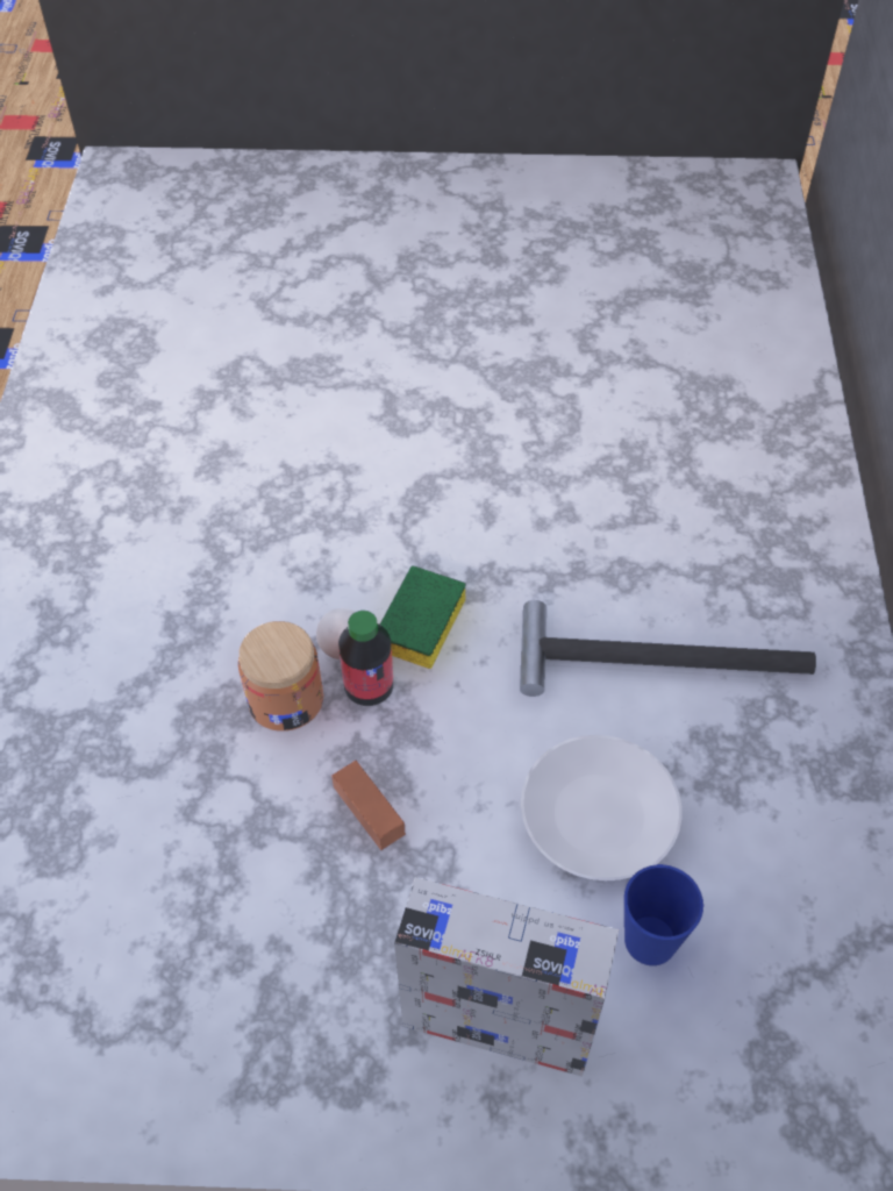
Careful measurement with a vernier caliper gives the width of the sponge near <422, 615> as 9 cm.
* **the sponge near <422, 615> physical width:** 9 cm
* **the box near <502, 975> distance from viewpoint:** 123.6 cm
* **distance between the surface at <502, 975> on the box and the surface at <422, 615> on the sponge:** 61.7 cm
